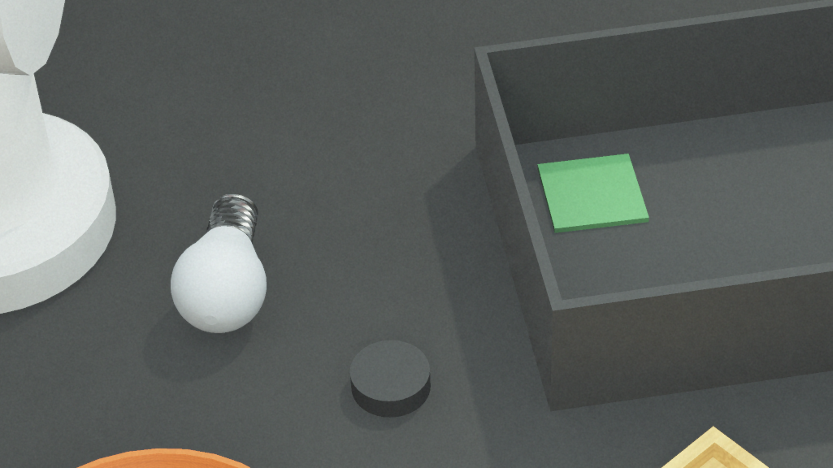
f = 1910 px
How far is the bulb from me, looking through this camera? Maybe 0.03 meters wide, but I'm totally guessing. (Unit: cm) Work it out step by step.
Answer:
True span ≈ 4.4 cm
Endpoints: (193, 244), (265, 290)
Span in pixels = √((265 − 193)² + (290 − 244)²) = 85 px
Distance from the camera = focal length × true span / span in pixels = 1910 × 4.4 / 85 = 98.9 cm
